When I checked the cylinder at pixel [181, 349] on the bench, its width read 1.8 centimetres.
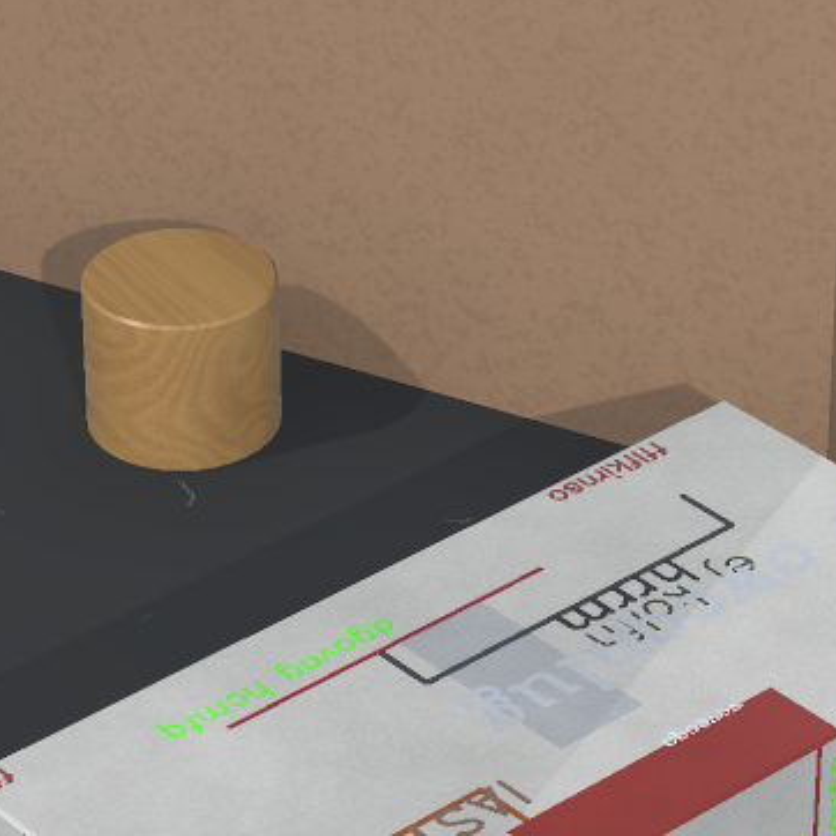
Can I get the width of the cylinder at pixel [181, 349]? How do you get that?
Physical size = 1.8 cm (your figure)
There's nothing to calculate: the width is 1.8 cm.
